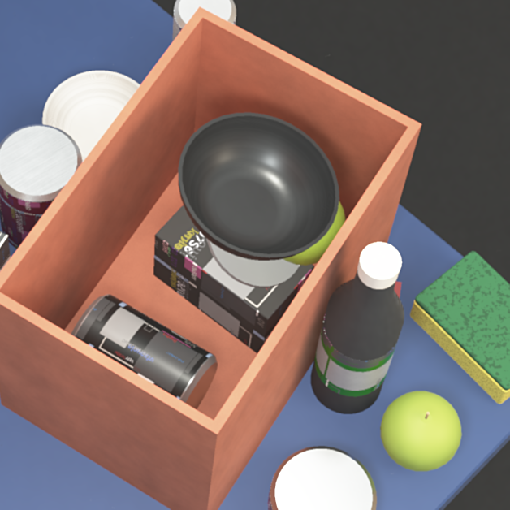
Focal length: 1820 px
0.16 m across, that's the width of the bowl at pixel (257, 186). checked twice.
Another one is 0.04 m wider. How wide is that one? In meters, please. 0.2 m
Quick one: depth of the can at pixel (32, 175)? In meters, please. 1.93 m
